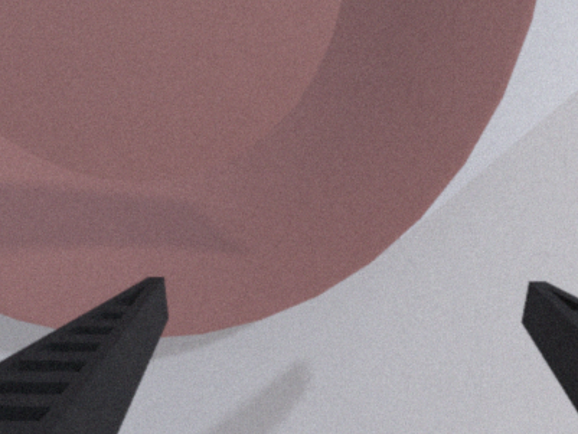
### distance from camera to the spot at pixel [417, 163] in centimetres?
16.4 cm

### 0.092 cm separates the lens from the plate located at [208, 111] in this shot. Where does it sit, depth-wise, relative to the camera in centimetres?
About 17.8 cm, going by the photo. Is 0.092 cm a typo?

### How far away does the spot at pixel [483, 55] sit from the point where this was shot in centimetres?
15.1 cm

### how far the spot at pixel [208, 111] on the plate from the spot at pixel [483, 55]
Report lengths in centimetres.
9.5 cm

